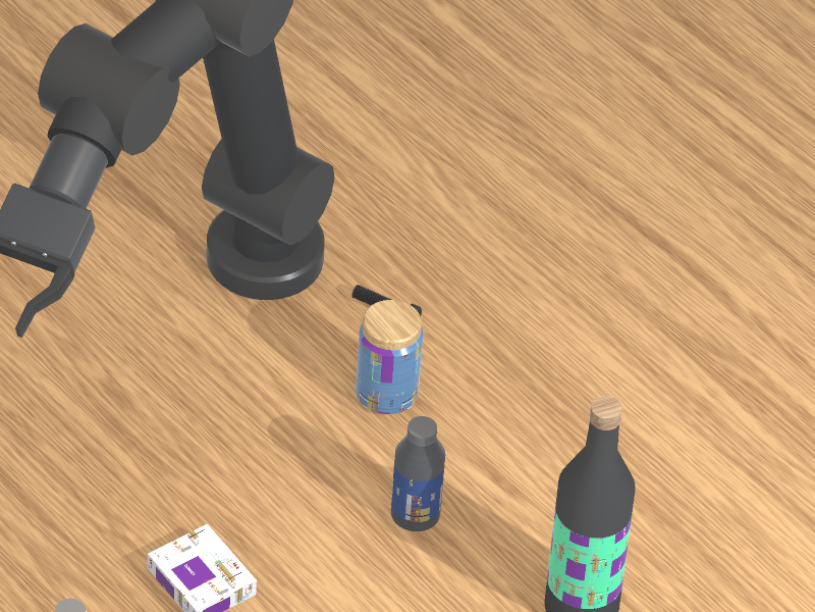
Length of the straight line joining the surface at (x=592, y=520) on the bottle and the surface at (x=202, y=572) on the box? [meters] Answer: 0.41m.
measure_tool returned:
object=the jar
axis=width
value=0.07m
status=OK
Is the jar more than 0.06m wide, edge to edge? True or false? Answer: True.
